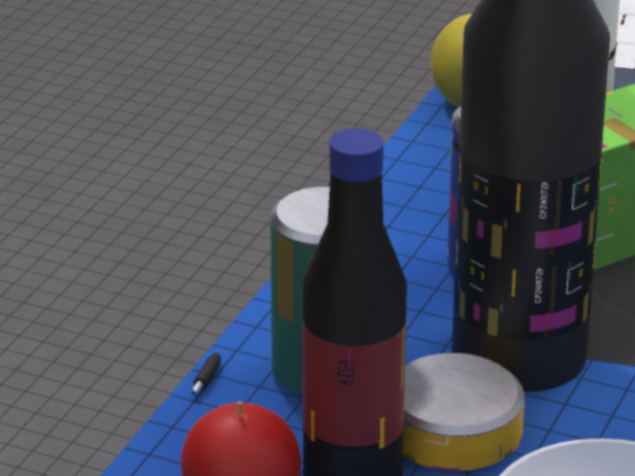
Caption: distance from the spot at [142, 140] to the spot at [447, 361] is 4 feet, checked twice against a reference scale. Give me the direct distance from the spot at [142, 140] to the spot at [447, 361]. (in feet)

4 feet

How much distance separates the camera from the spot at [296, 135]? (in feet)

7.4 feet

